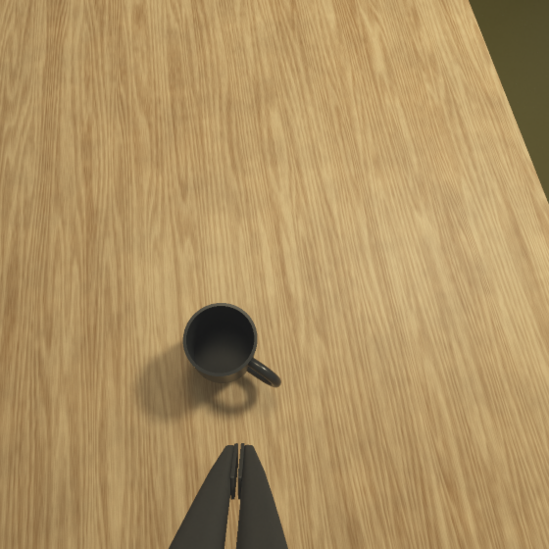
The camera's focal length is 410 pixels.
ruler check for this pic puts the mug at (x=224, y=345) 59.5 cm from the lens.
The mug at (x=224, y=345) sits 59.5 cm from the camera.
